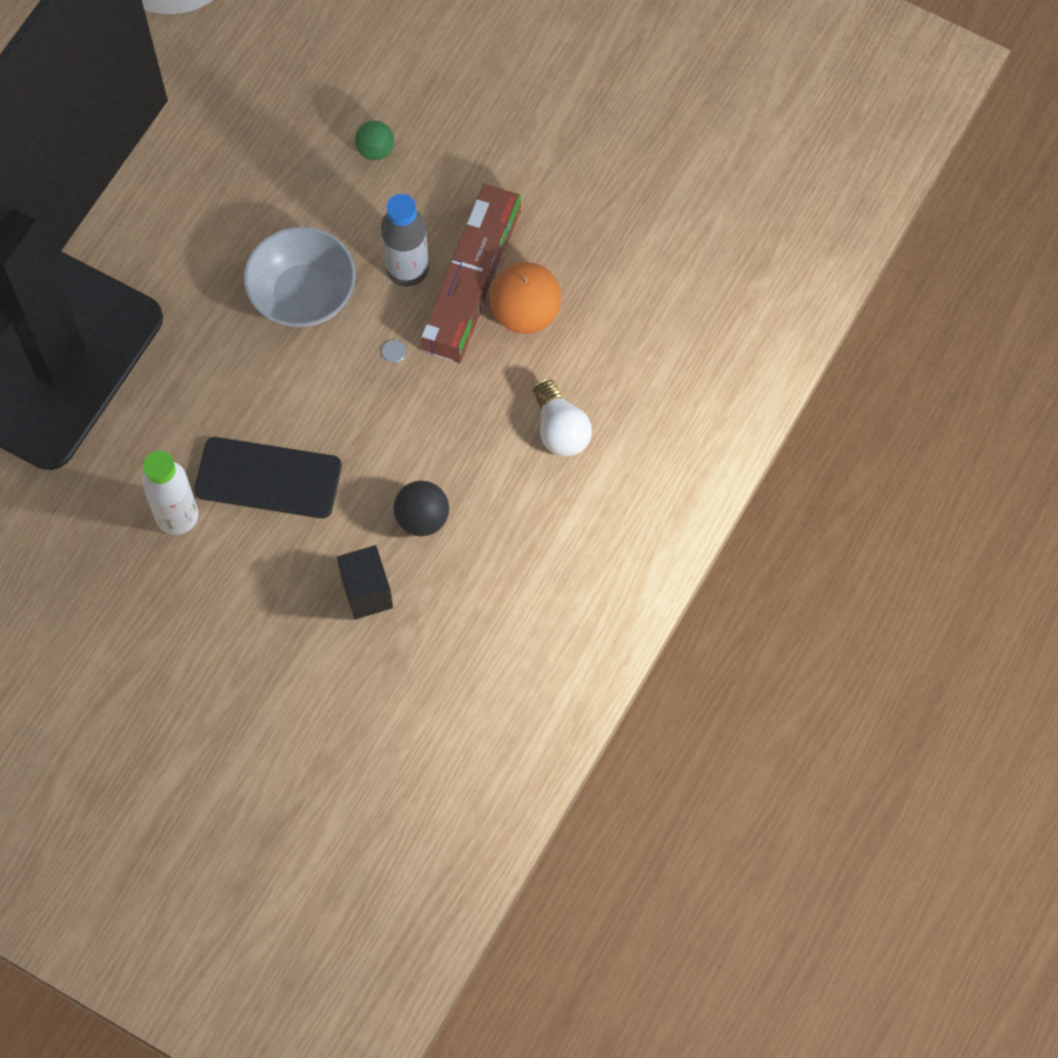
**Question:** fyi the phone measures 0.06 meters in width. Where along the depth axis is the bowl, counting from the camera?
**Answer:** 2.34 meters

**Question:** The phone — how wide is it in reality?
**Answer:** 0.06 meters

